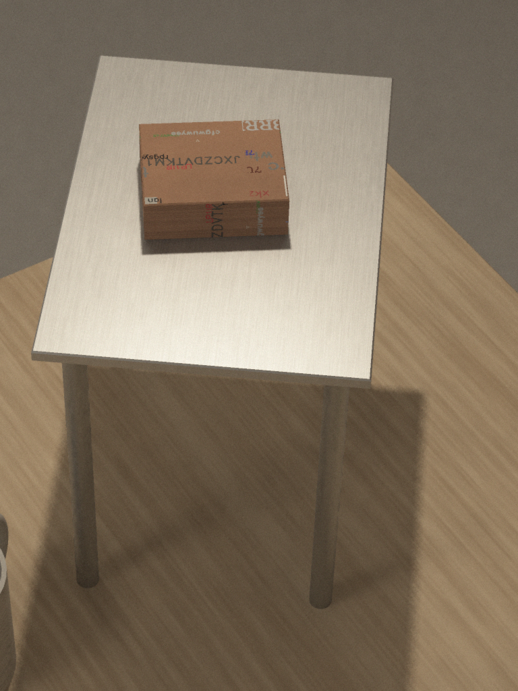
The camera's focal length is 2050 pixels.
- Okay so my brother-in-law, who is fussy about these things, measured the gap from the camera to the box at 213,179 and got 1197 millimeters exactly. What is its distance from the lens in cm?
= 119.7
